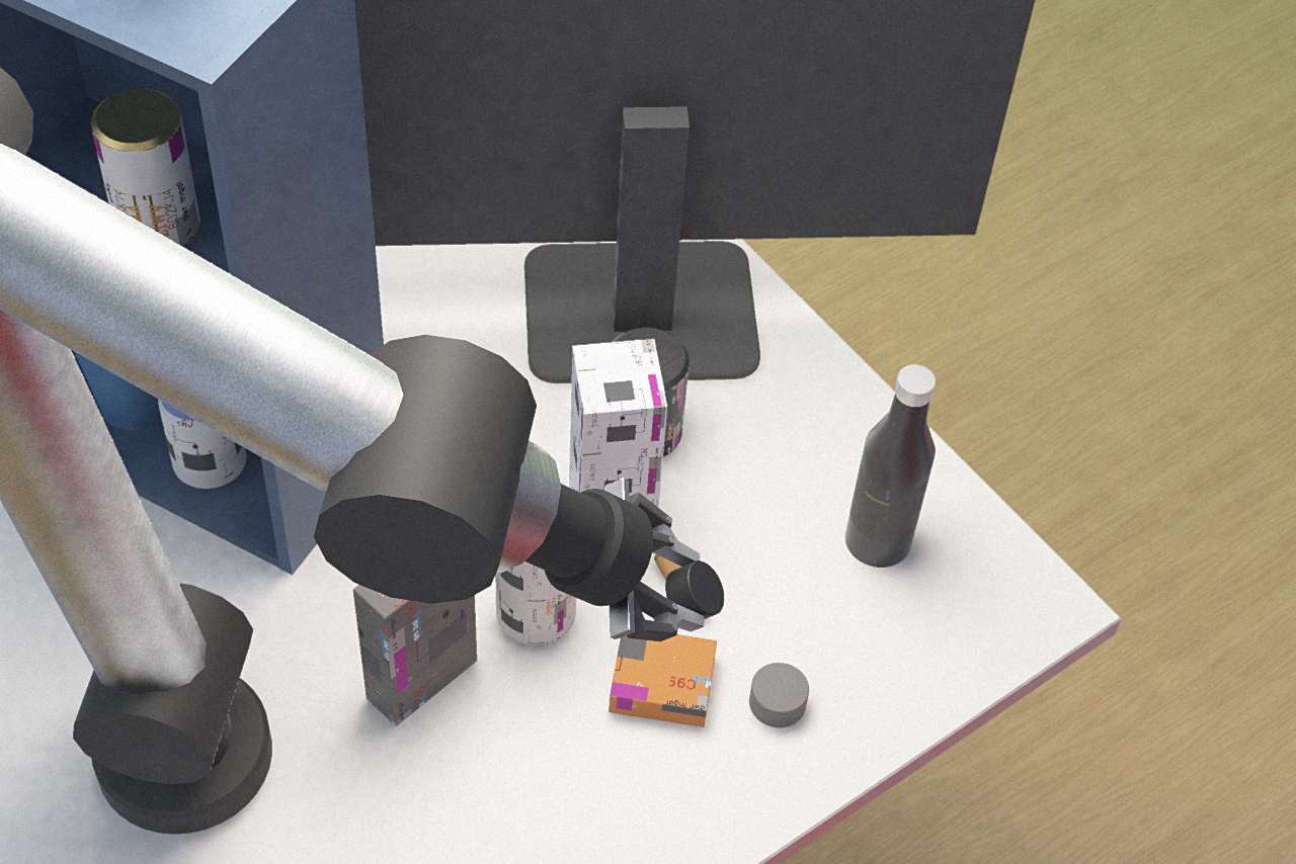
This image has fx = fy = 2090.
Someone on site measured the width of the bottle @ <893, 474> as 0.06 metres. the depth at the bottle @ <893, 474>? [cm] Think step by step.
Real size: about 6.0 cm (from the question)
Endpoints: (861, 457), (929, 474)
Size in pixels = sqrt((929 - 861)^2 + (474 - 457)^2) = 70 px
Depth = focal length * real size / size in pixels = 2090 * 6.0 / 70 = 179.1 cm
